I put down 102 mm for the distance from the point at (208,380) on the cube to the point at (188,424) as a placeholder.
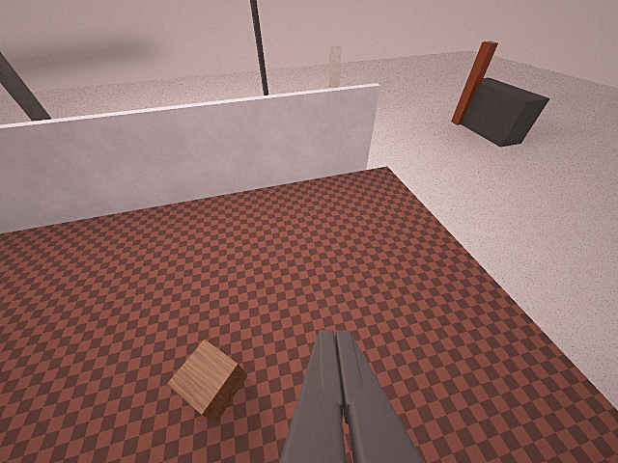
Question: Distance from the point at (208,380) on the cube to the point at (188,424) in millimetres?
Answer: The distance from the point at (208,380) on the cube to the point at (188,424) is 67 mm.

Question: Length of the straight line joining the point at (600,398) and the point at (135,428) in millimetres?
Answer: The distance from the point at (600,398) to the point at (135,428) is 521 mm.

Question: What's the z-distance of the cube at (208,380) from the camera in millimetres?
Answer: The z-distance from the camera to the cube at (208,380) is 249 mm.

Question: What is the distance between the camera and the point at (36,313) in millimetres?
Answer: The range from the camera to the point at (36,313) is 361 mm.

